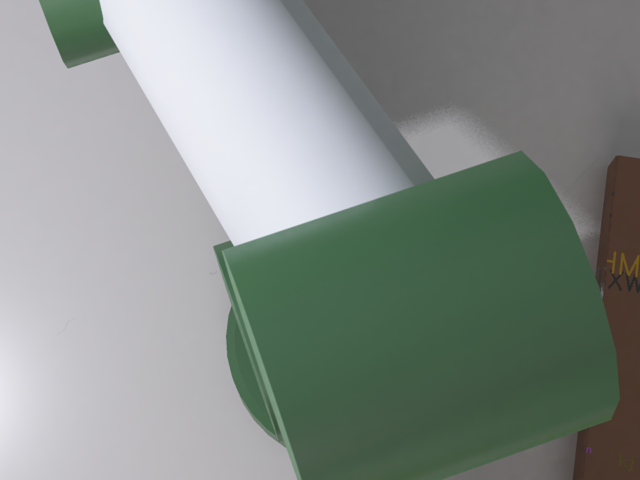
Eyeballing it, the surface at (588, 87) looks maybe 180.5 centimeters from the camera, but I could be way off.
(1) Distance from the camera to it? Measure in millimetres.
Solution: Approx. 684 mm
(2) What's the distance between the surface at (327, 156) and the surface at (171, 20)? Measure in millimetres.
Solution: Approx. 85 mm
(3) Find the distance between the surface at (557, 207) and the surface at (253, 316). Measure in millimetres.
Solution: Approx. 86 mm
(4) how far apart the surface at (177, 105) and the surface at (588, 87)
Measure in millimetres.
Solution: Approx. 305 mm
